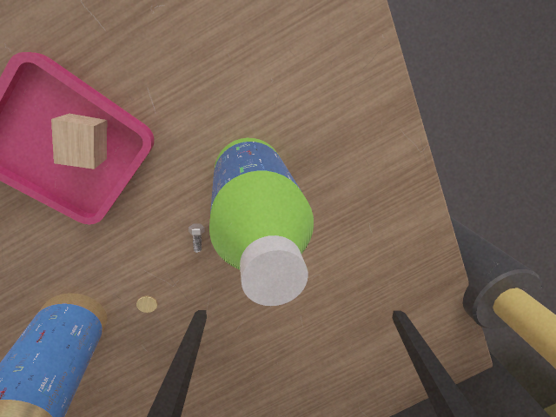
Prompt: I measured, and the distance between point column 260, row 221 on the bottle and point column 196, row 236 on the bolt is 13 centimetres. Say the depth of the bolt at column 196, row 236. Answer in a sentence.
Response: The depth at the bolt at column 196, row 236 is 24.9 centimetres.

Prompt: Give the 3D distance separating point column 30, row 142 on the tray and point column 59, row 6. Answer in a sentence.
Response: The vector from point column 30, row 142 on the tray to point column 59, row 6 has a length of 8.5 centimetres.

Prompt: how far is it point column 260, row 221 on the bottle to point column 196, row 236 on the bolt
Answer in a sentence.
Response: From point column 260, row 221 on the bottle to point column 196, row 236 on the bolt it is 13 centimetres.

